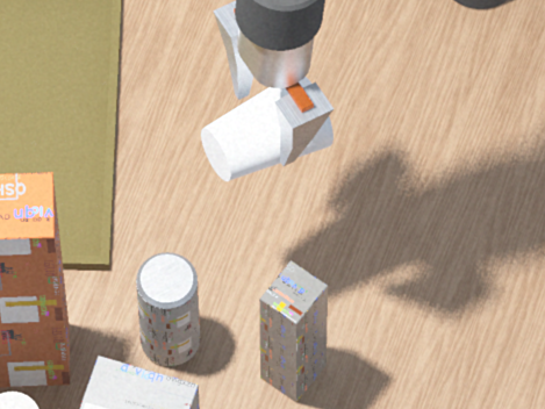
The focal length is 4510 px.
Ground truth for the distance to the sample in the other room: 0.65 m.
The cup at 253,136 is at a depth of 3.78 m.
